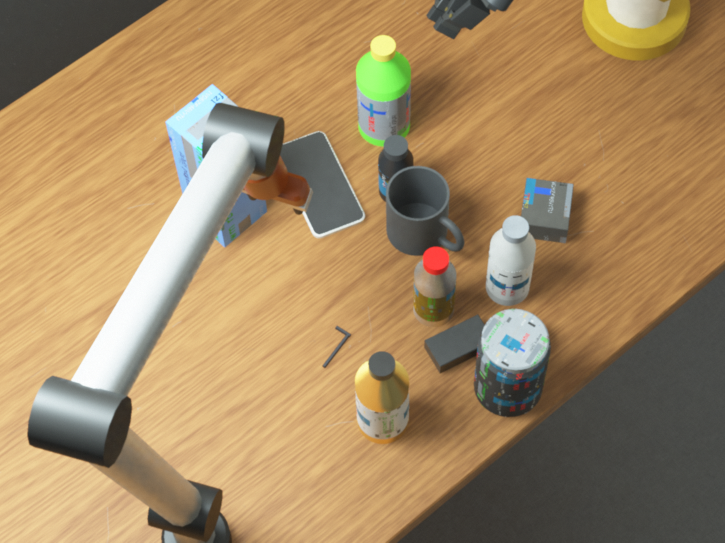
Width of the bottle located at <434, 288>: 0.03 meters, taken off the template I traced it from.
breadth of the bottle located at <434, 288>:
0.03 meters.
